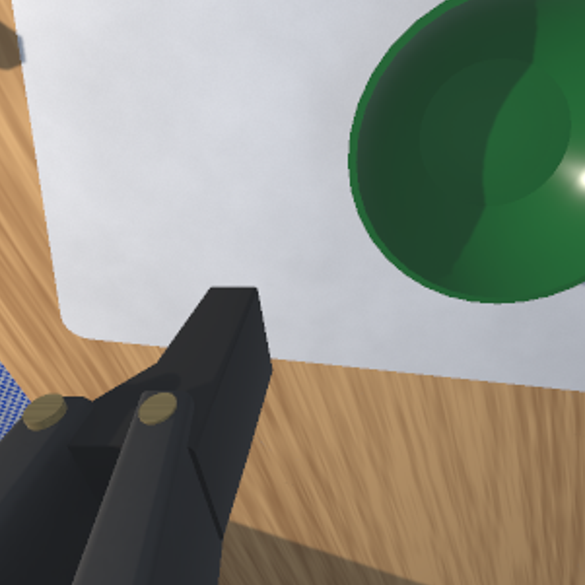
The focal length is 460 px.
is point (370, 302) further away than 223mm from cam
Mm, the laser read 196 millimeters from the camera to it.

no

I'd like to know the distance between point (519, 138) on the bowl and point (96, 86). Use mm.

145mm

